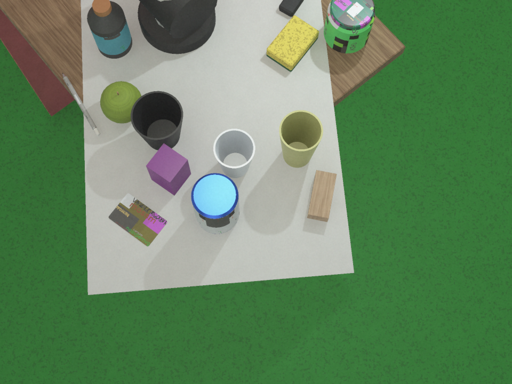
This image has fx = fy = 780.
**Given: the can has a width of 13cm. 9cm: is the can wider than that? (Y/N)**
Y

